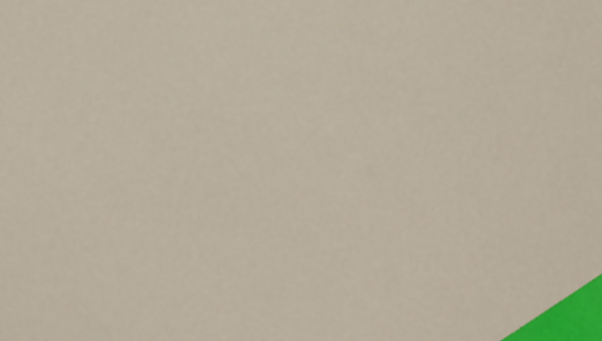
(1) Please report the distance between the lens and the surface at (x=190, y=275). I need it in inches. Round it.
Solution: 5 inches or so.
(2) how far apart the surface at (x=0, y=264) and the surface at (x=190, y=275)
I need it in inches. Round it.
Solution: Somewhere around 1 inch.
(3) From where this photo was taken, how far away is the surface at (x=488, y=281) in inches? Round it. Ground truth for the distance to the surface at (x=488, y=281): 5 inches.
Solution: 5 inches from the camera.
